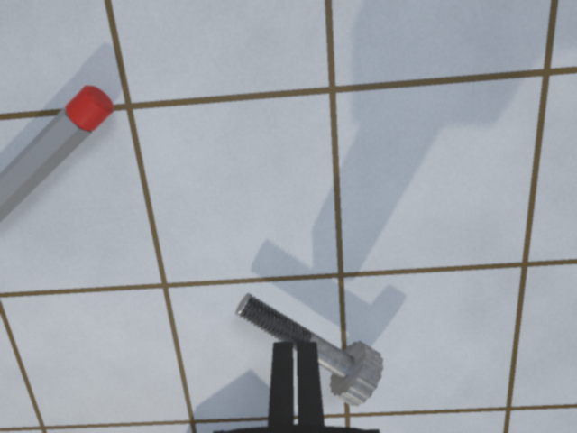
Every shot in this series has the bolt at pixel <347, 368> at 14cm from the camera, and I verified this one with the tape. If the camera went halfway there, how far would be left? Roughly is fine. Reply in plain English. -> It works out to 7cm.
